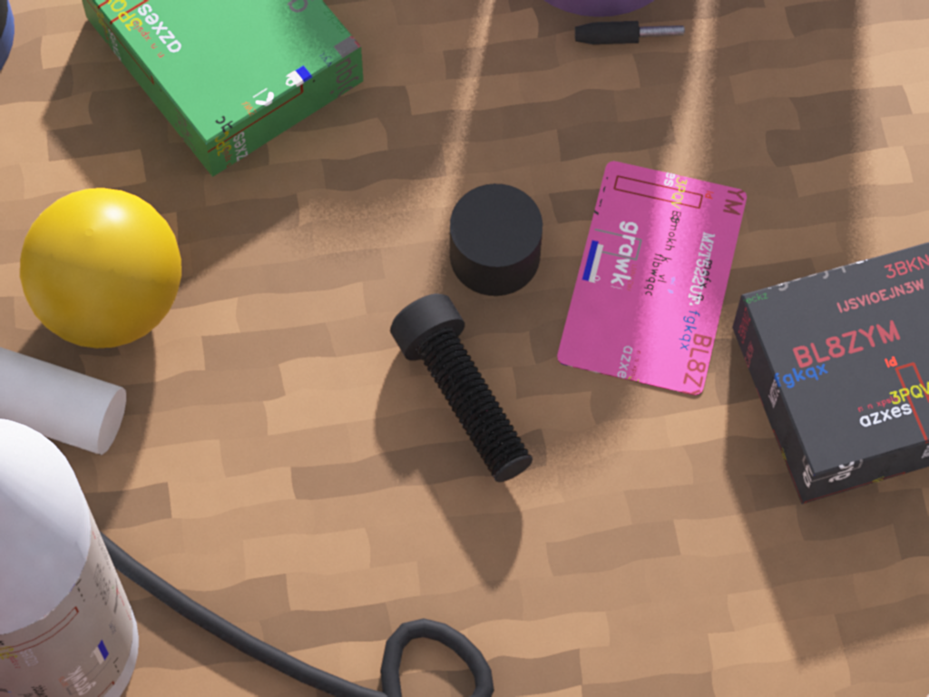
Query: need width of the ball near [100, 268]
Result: ~5.6 centimeters.
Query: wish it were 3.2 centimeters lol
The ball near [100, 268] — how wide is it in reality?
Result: ~5.6 centimeters.
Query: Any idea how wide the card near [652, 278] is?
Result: ~5.4 centimeters.
